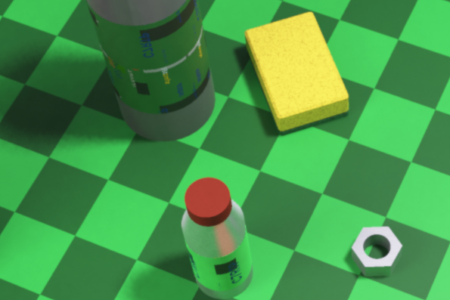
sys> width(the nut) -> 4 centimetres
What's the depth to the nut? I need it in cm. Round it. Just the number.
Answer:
99
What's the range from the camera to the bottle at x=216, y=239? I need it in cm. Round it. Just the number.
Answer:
89
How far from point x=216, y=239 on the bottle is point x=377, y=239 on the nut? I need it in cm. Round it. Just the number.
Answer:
16
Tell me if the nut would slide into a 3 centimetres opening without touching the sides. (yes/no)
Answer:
no
